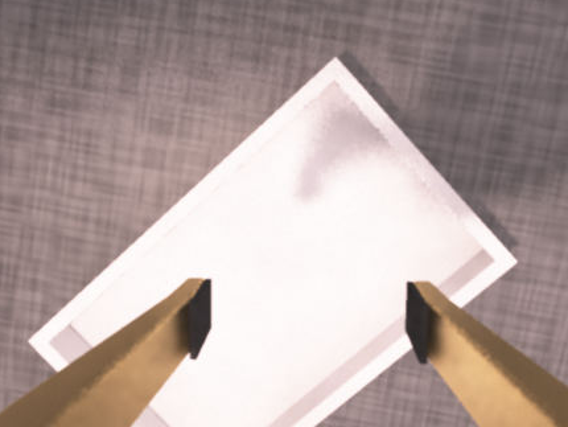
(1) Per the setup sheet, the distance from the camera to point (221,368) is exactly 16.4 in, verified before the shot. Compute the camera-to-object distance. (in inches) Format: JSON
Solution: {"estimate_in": 16.4}
